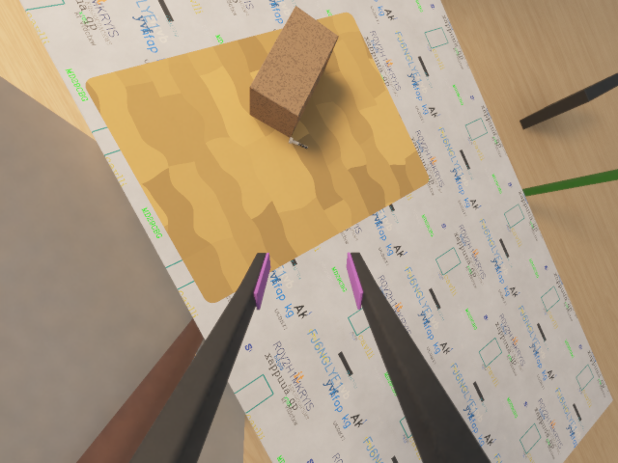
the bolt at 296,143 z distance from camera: 343 millimeters
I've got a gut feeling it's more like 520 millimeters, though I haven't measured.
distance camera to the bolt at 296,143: 343 millimeters
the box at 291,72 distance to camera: 290 millimeters
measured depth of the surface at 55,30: 280 millimeters
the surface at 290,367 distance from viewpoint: 326 millimeters
